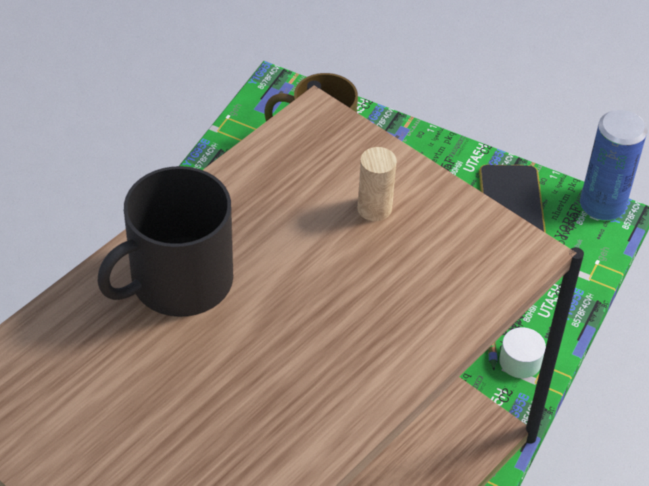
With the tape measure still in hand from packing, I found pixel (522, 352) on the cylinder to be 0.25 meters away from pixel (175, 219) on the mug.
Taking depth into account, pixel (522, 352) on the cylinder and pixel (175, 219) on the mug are 0.25 meters apart.
